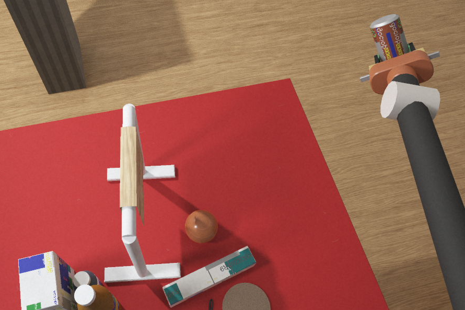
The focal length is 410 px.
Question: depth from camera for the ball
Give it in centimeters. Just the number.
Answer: 86.9

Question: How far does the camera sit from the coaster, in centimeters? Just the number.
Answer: 86

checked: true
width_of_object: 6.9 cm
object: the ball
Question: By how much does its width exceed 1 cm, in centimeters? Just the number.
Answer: 5.9

